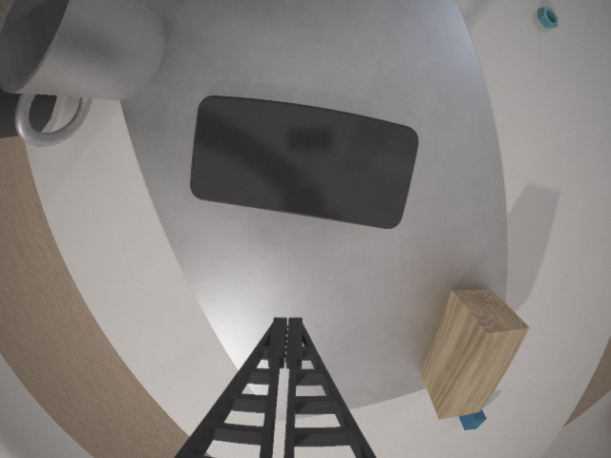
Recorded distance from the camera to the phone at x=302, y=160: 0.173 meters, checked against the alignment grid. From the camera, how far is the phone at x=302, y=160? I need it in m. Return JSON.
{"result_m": 0.173}

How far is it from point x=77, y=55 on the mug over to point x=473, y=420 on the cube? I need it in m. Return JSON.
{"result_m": 0.495}

